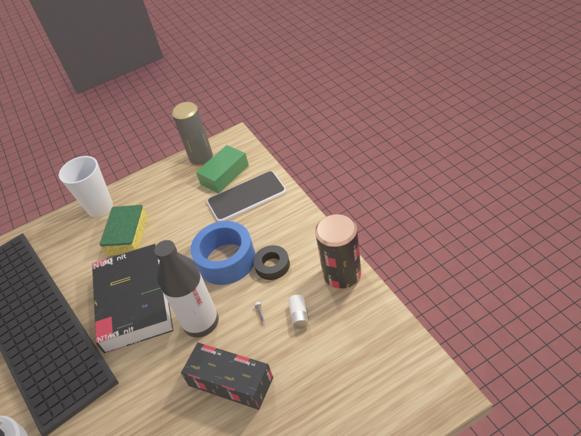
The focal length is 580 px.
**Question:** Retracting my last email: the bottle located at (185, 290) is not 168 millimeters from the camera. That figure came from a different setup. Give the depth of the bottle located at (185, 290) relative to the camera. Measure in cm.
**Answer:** 85.7

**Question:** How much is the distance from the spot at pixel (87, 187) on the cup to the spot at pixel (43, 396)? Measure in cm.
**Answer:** 39.6

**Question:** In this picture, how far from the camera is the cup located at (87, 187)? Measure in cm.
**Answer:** 111

